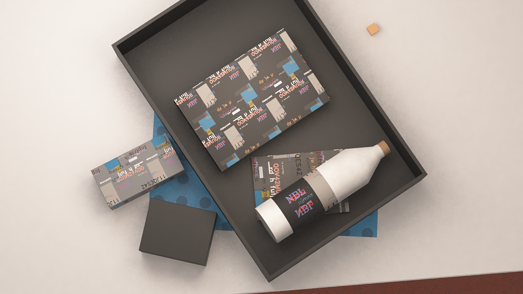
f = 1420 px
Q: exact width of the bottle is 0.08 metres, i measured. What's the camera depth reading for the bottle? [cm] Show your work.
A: True span ≈ 8.0 cm, as given
Edges: (314, 169), (337, 203)
Apparent span = sqrt((337 - 314)^2 + (203 - 169)^2) = 41 px
Depth = focal length * true span / apparent span = 1420 * 8.0 / 41 = 277.1 cm
